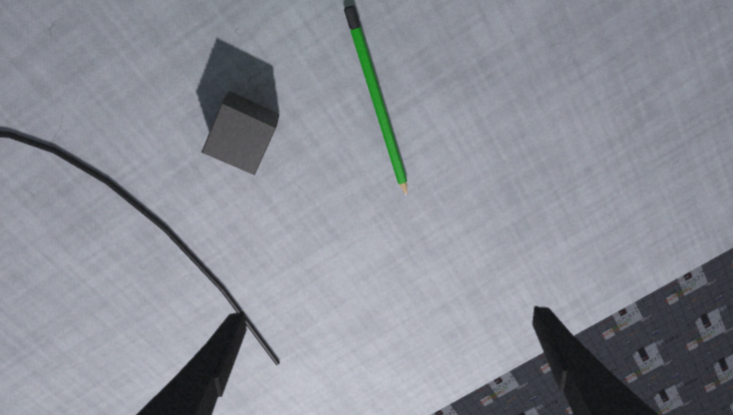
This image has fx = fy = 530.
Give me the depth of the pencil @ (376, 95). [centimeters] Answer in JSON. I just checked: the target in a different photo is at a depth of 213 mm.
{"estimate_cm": 35}
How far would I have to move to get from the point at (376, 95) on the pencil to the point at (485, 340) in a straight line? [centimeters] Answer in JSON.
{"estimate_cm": 22.9}
